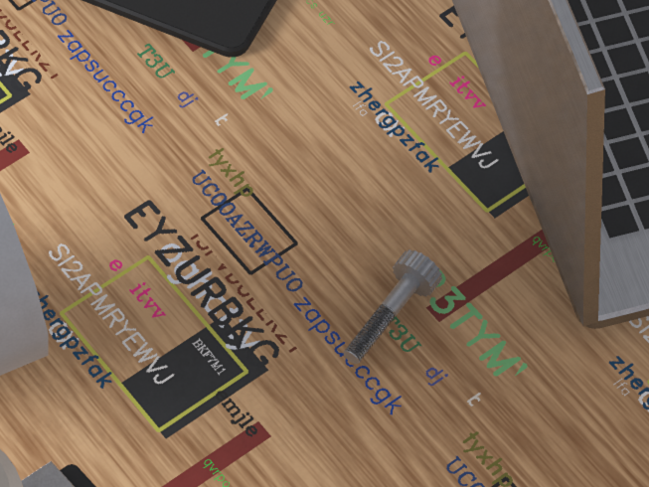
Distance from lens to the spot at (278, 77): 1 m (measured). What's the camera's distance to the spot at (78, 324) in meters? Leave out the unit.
0.9
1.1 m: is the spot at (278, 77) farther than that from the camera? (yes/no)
No.
